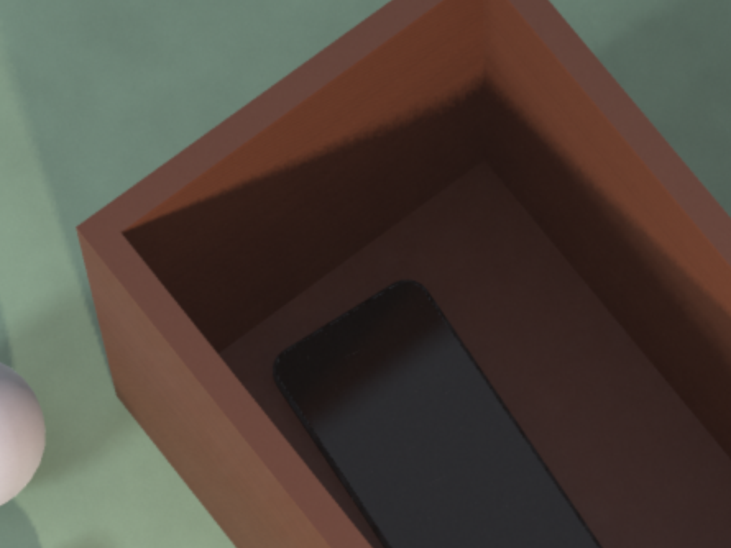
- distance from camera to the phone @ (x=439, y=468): 2.09 metres
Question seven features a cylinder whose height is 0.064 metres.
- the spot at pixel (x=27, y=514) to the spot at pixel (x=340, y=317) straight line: 0.16 metres
